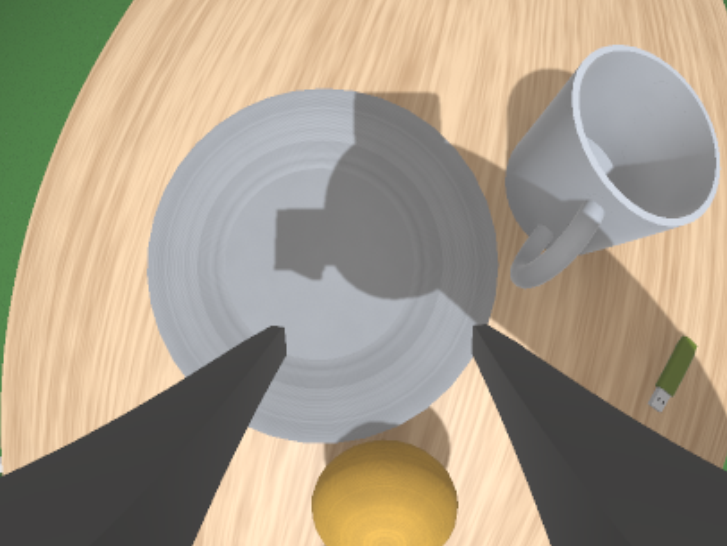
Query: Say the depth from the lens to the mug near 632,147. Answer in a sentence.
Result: The distance from the camera to the mug near 632,147 is 6.6 inches.
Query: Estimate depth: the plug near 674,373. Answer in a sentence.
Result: In camera coordinates, the plug near 674,373 has a depth of 6.9 inches.
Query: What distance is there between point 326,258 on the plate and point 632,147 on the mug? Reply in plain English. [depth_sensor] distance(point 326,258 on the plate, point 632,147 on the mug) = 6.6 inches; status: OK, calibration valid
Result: Straight-line distance, point 326,258 on the plate to point 632,147 on the mug: 6.6 inches.
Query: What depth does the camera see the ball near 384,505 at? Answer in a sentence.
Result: The range from the camera to the ball near 384,505 is 4.8 inches.
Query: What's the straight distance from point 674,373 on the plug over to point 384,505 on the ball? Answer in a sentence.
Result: The direct distance between point 674,373 on the plug and point 384,505 on the ball works out to 6.8 inches.
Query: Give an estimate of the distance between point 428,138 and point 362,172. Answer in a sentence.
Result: Going straight from point 428,138 to point 362,172 covers 1.5 inches.
